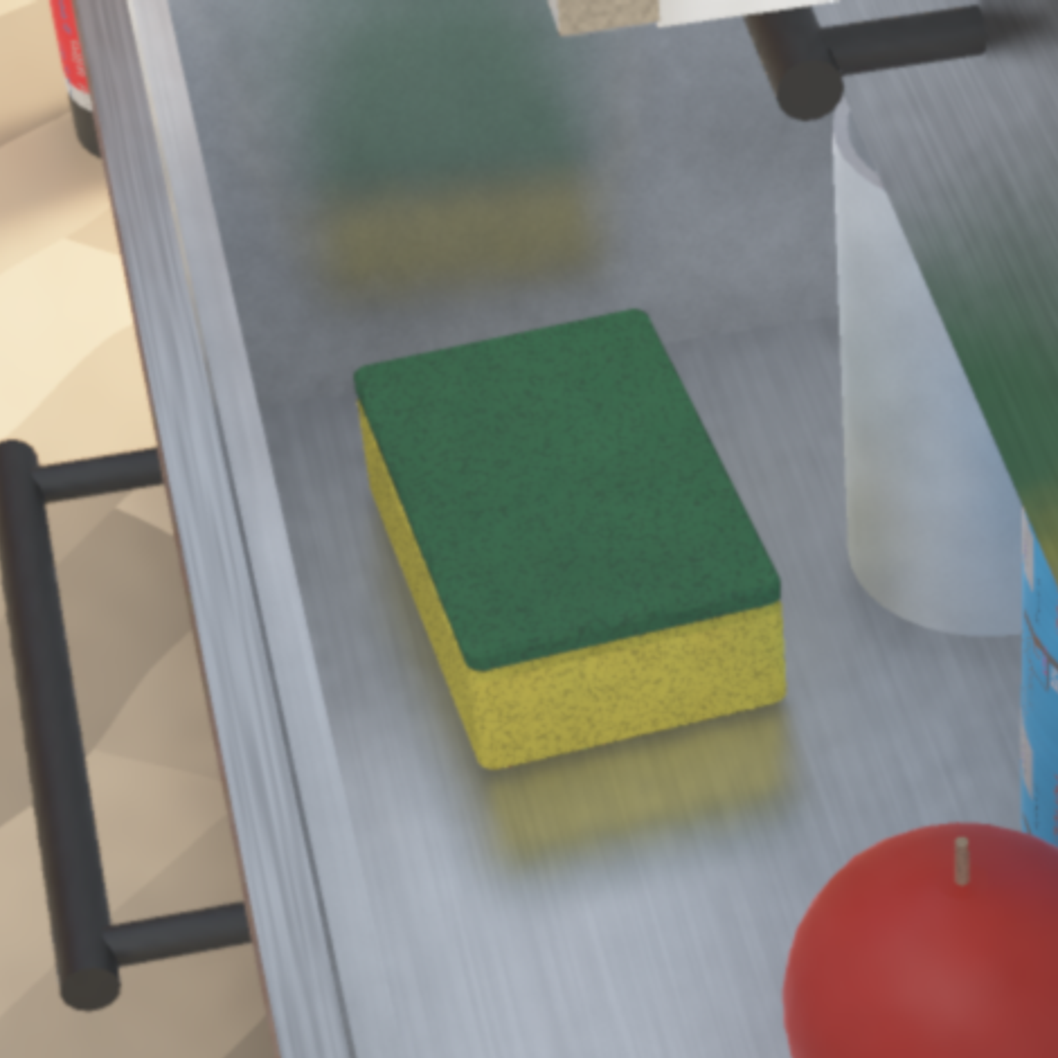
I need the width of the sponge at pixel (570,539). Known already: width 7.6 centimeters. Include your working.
Actual span = 7.6 cm, as given
There's nothing to calculate: the width is 7.6 cm.
